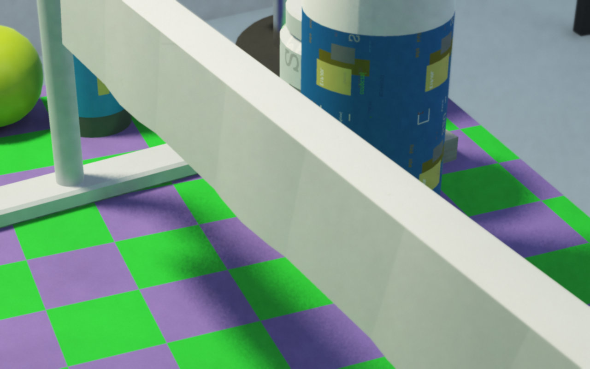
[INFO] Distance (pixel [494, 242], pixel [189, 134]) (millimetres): 179
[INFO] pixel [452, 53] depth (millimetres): 3240
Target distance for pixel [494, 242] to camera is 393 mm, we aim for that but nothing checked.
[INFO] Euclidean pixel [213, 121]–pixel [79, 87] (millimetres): 312
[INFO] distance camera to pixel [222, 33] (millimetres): 3345
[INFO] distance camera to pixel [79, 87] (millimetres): 775
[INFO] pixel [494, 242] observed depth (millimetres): 369
